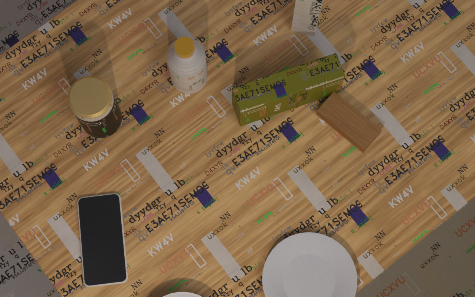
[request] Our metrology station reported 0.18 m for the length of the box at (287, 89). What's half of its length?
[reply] 0.09 m.
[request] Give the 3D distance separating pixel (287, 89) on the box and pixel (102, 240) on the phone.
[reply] Approx. 0.37 m.
